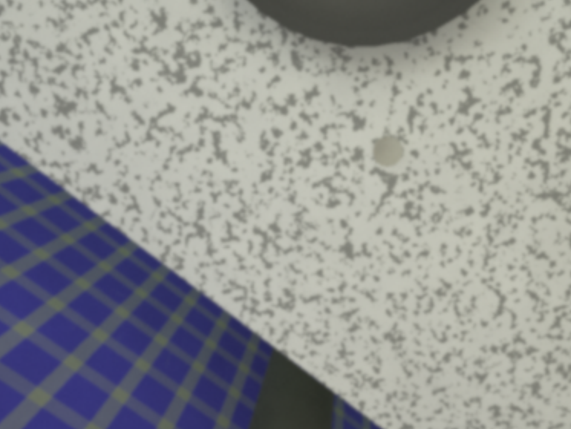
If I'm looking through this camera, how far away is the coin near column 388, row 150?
~376 mm
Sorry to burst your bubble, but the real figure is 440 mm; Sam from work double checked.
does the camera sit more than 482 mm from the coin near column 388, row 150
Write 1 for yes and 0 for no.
0
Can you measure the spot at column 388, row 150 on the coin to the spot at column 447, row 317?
~173 mm
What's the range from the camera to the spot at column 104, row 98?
~466 mm
